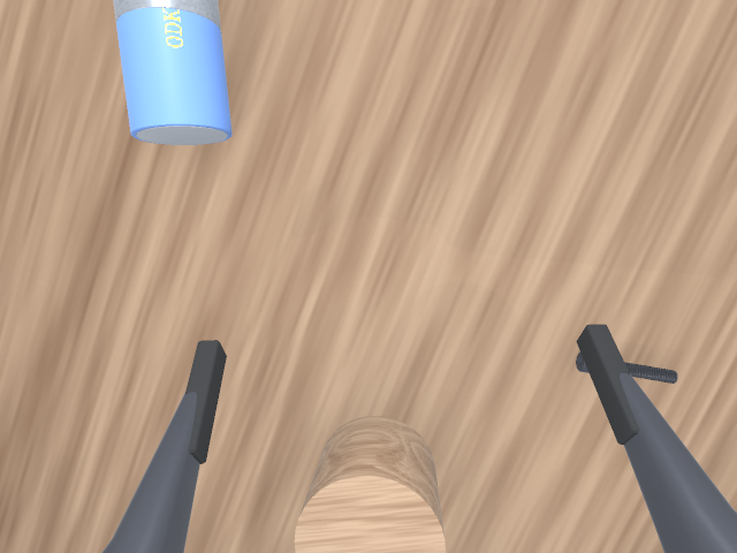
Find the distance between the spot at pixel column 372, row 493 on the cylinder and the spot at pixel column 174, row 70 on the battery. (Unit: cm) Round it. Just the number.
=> 11
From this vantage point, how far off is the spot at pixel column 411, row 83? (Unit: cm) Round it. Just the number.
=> 13
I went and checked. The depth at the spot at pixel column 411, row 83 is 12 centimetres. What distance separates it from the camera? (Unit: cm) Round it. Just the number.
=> 12
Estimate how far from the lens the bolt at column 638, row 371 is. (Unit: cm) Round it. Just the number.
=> 12
